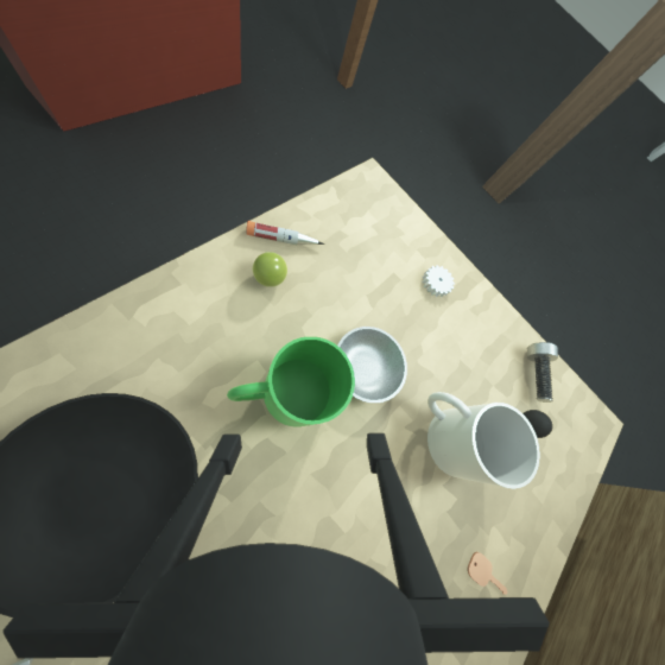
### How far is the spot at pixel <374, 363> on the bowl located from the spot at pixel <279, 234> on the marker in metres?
0.214

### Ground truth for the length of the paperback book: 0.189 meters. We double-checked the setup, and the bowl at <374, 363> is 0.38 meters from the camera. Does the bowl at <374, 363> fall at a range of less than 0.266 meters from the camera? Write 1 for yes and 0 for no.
0

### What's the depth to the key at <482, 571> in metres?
0.334

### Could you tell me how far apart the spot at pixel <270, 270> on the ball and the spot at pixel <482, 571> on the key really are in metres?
0.425

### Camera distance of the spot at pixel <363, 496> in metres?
0.328

